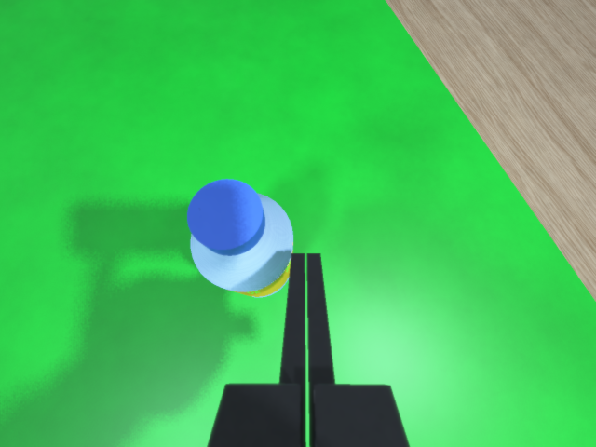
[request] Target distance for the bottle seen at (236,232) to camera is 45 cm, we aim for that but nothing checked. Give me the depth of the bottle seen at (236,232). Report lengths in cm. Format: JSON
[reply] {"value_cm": 10.5}
